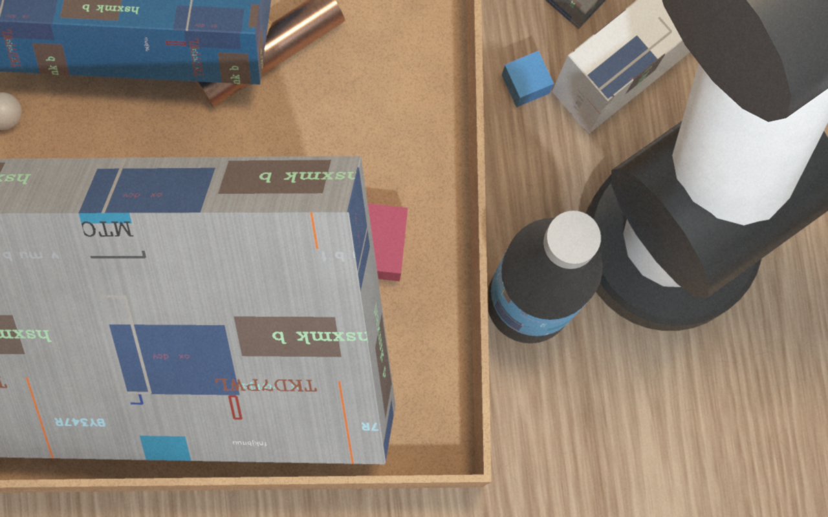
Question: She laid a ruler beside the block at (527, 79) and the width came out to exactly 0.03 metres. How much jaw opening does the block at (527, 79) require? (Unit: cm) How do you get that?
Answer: Physical size = 3.0 cm, as given
There's nothing to calculate: the width is 3.0 cm.
